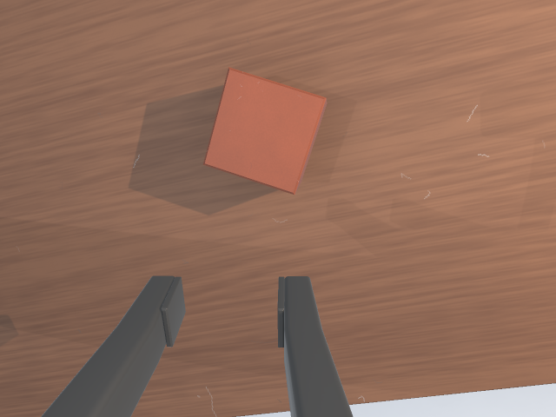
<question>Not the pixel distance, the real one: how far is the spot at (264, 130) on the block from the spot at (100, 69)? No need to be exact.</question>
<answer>0.14 meters</answer>
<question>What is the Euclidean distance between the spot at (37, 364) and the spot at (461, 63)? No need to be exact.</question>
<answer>0.4 meters</answer>
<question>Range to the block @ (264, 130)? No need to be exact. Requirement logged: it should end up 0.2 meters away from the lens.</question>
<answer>0.22 meters</answer>
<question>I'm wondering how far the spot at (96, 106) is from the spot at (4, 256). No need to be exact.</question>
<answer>0.15 meters</answer>
